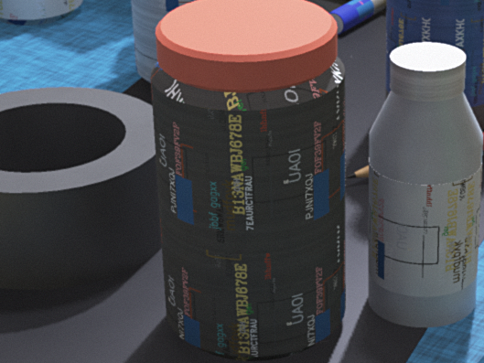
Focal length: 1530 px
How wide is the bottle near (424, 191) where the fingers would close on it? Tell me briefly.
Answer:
45 mm or so.
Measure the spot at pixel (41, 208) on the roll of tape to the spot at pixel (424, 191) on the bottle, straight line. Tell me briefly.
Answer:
About 167 mm, straight-line.
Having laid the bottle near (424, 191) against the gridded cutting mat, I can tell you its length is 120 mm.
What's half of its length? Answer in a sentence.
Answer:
It works out to 60 mm.
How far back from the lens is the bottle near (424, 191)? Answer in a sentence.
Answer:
It's 622 mm away.
